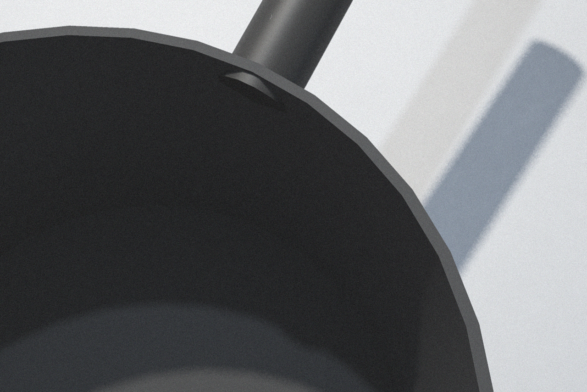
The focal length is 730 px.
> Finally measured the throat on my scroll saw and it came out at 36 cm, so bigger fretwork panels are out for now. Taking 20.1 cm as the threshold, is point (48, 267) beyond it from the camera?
Yes.
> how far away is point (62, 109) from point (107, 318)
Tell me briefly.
Looks like 8.9 cm.
